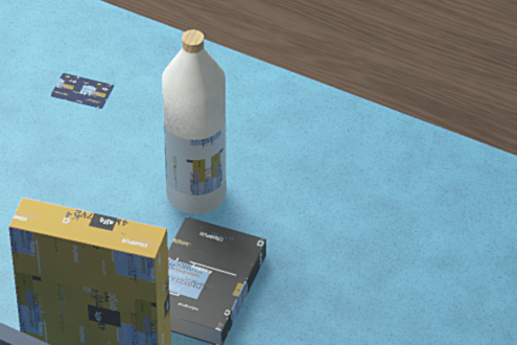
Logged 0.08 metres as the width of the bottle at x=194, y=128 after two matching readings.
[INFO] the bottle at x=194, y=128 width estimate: 0.08 metres
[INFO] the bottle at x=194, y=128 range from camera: 3.03 metres
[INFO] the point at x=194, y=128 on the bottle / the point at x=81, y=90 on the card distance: 0.34 metres
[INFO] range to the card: 3.33 metres
